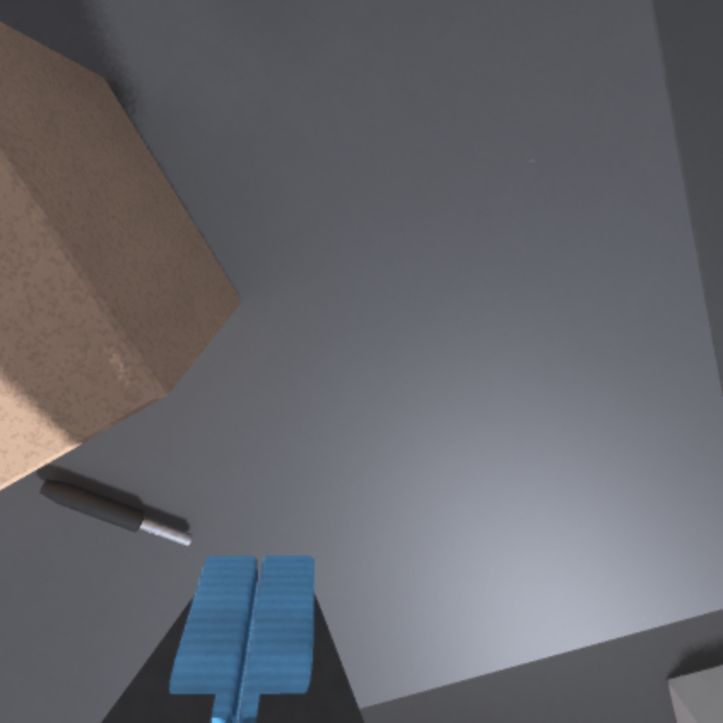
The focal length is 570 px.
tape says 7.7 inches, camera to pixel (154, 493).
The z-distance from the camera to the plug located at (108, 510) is 7.4 inches.
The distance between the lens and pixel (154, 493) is 7.7 inches.
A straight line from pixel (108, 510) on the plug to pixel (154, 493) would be 0.6 inches long.
